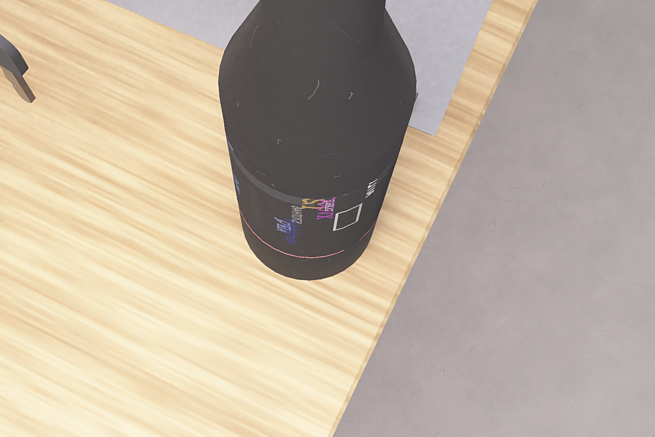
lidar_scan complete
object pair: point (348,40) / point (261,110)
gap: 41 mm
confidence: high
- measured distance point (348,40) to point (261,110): 41 mm.
